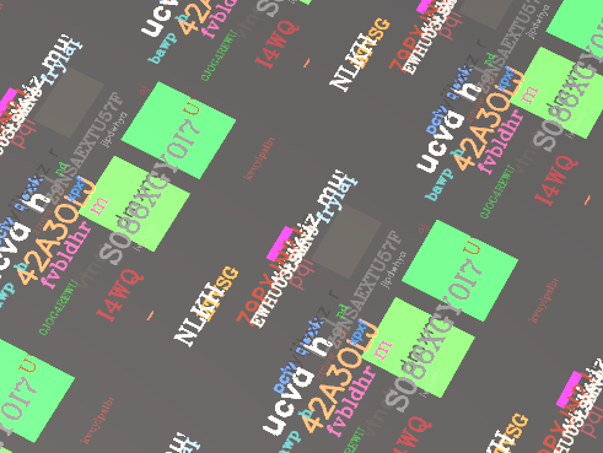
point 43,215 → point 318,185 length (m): 0.05
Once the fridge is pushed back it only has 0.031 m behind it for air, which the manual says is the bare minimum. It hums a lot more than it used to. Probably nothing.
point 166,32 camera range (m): 0.503
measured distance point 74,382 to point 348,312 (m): 0.05
